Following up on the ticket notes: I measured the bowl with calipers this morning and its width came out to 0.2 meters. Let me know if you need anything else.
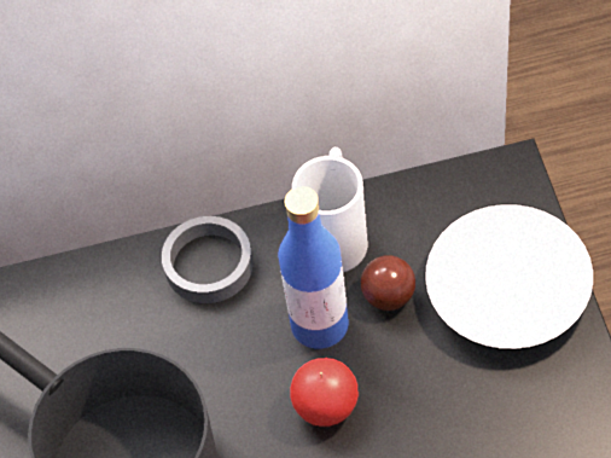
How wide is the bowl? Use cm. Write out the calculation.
Physical size ~ 20.0 cm, as given
No estimate is needed, so the answer is 20.0 cm.
